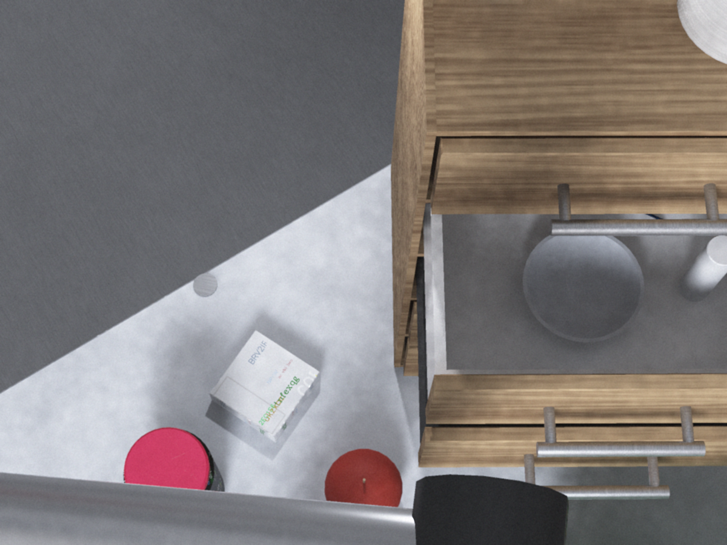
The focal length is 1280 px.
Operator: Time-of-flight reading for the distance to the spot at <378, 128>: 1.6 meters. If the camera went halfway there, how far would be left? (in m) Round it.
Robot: 0.8 meters
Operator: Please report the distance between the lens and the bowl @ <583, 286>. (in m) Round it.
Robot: 0.73 meters
